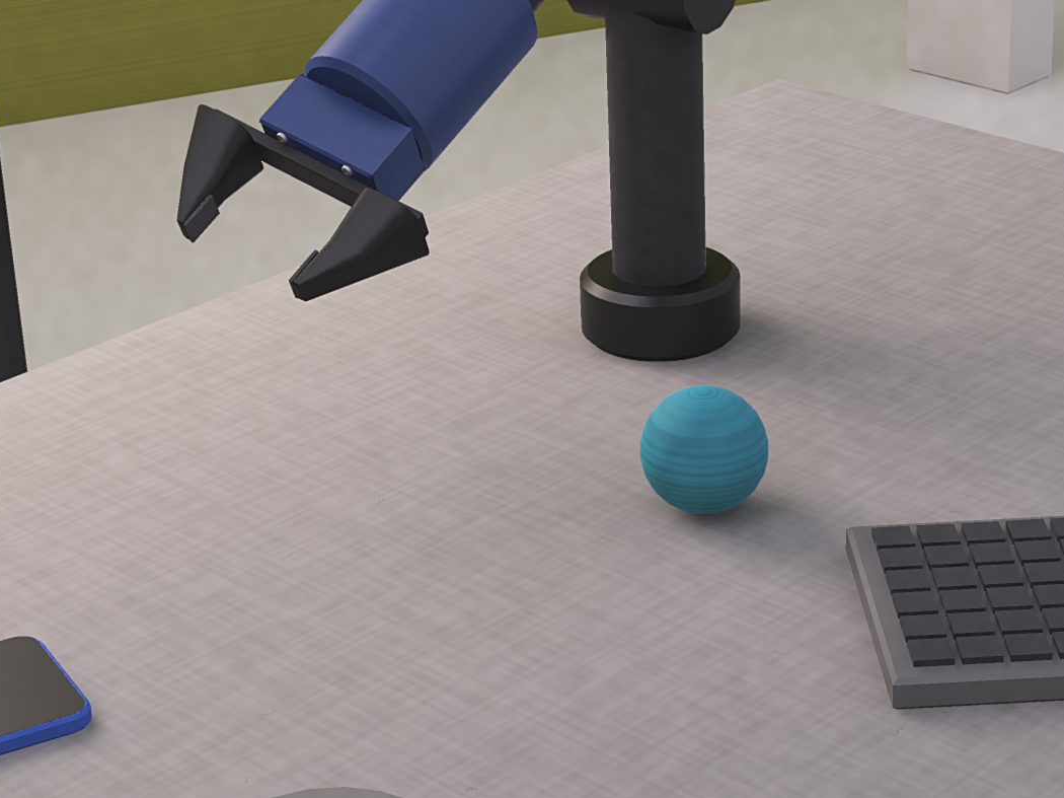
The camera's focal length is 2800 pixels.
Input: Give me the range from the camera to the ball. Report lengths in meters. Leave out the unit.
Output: 1.21
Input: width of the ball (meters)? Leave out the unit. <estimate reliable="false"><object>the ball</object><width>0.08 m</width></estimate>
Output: 0.06
